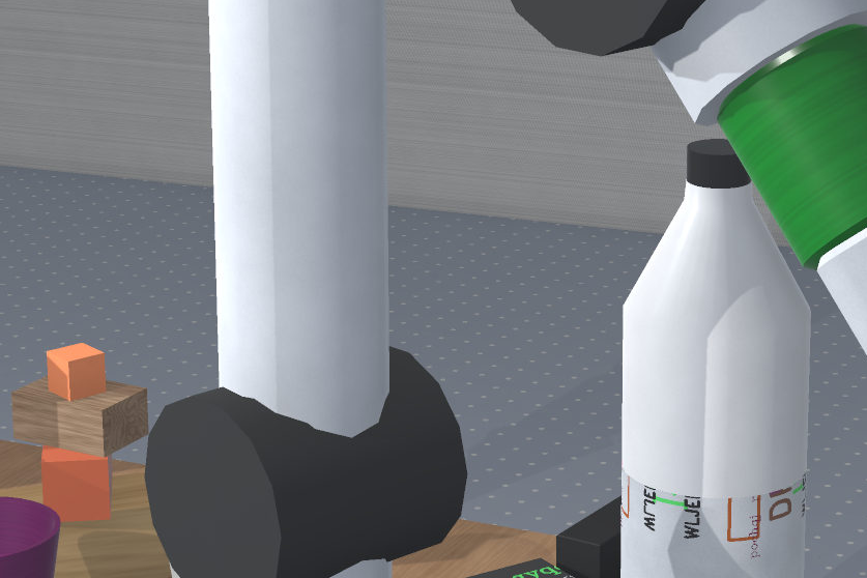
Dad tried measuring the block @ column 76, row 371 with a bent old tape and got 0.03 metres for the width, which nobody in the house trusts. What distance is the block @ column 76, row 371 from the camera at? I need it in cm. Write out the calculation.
True span ≈ 3.3 cm
Edges: (47, 373), (105, 370)
Span in pixels = √((105 - 47)² + (373 - 370)²) = 58 px
Focal length ≈ 2740 px
Depth = focal length · true span / span in pixels = 2740 · 3.3 / 58 = 155.9 cm
